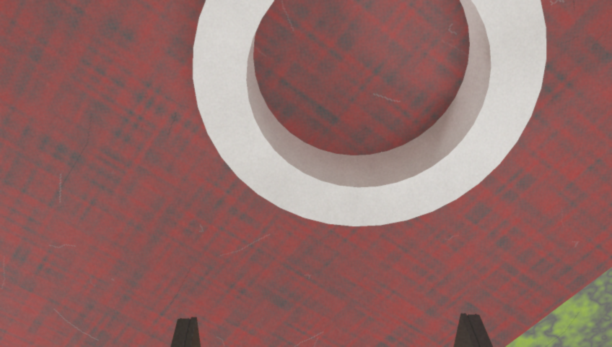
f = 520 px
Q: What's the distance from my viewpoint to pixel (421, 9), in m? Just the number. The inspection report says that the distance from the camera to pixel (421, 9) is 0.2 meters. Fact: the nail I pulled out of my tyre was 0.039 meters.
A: 0.2
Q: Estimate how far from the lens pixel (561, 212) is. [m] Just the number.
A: 0.247
